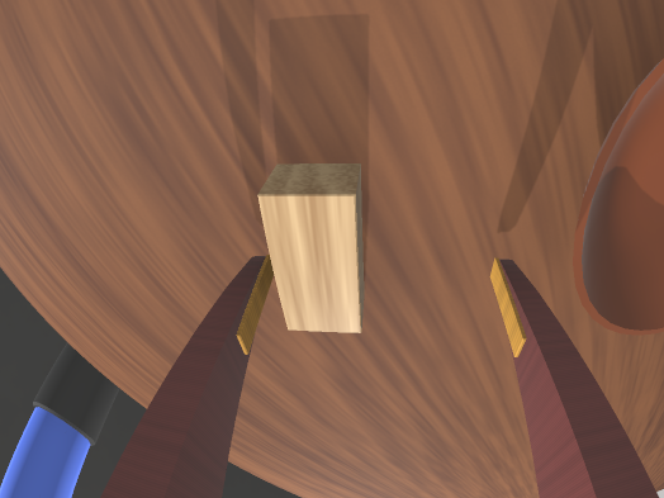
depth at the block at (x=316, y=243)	10.2 centimeters.
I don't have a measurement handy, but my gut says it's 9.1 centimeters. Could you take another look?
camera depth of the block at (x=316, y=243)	10.2 centimeters.
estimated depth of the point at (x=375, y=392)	18.5 centimeters.
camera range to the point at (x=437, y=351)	15.8 centimeters.
